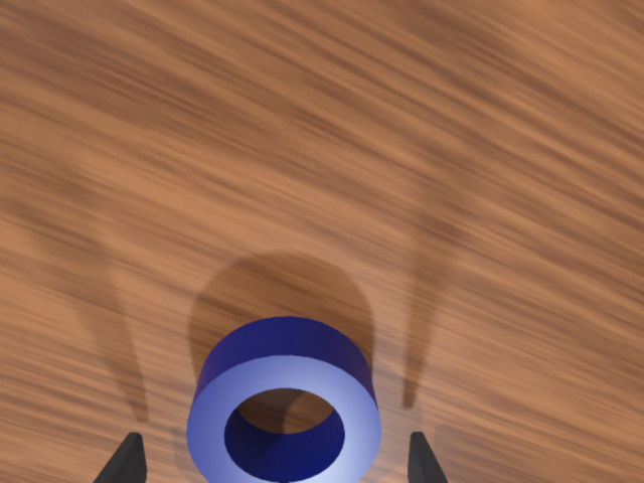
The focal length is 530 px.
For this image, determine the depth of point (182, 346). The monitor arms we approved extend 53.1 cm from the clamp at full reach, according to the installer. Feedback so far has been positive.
Roughly 15 cm.
